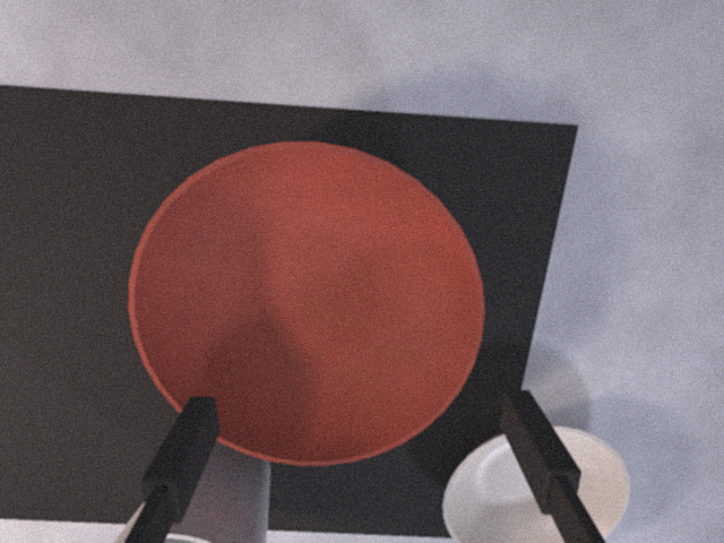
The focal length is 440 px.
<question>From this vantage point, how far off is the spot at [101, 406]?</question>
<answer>30.1 cm</answer>
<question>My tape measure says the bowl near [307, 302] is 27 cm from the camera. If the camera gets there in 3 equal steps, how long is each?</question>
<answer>9 cm</answer>
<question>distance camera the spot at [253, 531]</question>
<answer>24.6 cm</answer>
